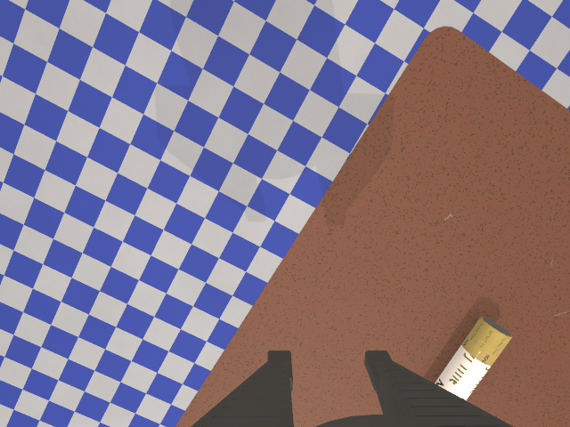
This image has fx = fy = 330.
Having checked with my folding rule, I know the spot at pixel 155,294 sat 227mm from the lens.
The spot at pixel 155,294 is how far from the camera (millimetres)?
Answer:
227mm
